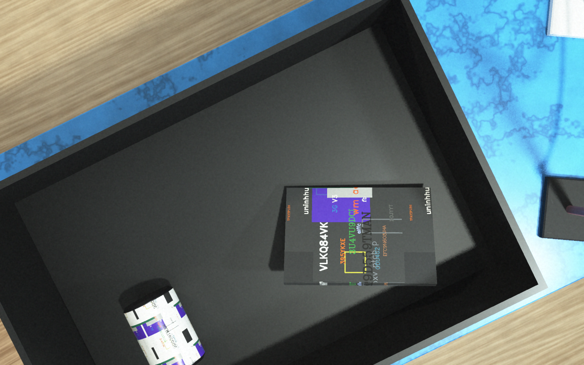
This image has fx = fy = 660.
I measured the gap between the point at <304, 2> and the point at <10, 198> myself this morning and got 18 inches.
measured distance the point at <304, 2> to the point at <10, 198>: 18 inches
